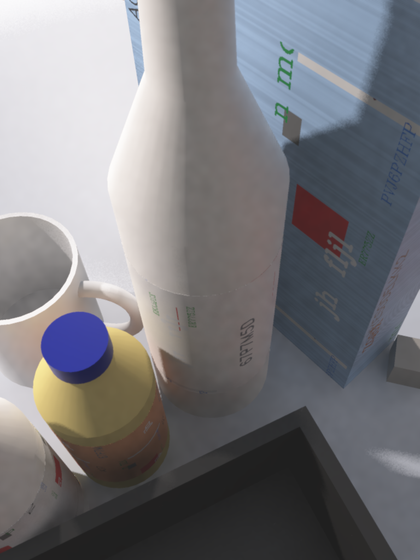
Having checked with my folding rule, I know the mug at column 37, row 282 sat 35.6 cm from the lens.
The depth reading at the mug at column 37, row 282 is 35.6 cm.
